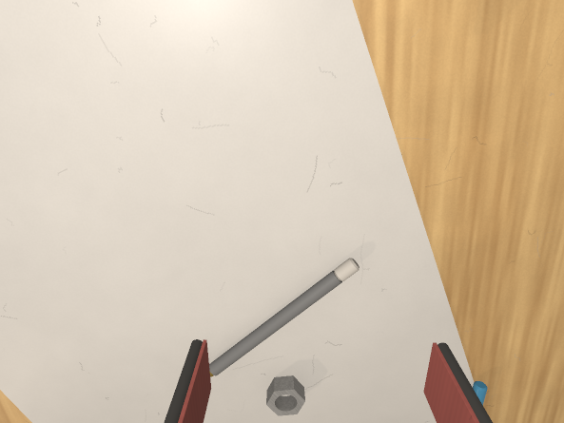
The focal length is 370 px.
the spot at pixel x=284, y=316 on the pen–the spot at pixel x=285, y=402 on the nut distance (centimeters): 6.3
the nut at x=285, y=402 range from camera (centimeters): 21.5
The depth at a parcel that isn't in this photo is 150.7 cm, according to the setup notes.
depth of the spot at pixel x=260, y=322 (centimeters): 19.9
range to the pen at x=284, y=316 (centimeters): 18.9
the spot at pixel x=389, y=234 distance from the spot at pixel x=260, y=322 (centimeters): 8.3
